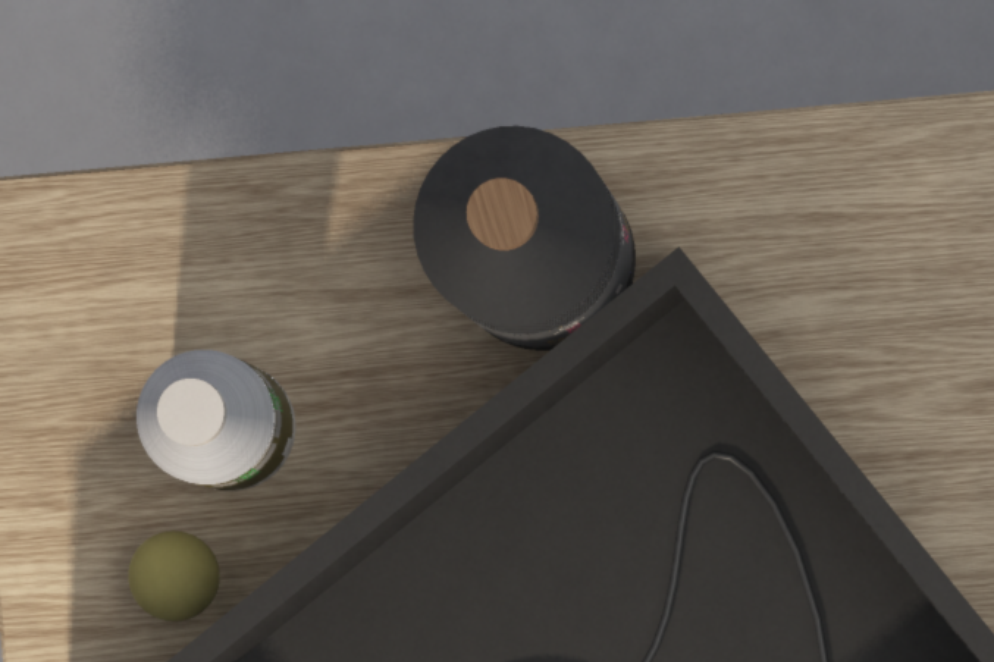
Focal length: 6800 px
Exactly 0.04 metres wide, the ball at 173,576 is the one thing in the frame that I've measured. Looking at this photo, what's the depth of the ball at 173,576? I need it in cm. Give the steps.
Real size ≈ 4.0 cm (from the question)
Endpoints: (142, 544), (204, 606)
Apparent size = sqrt((204 - 142)^2 + (606 - 544)^2) = 88 px
Distance from the camera = focal length * real size / apparent size = 6800 * 4.0 / 88 = 309.1 cm
